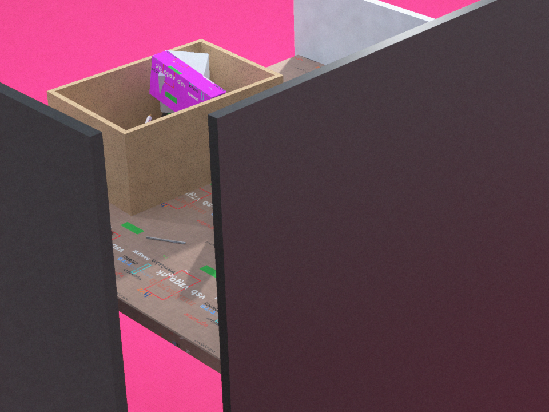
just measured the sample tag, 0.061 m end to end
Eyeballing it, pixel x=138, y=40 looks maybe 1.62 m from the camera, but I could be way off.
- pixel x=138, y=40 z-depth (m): 5.5
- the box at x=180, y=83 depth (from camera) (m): 2.7
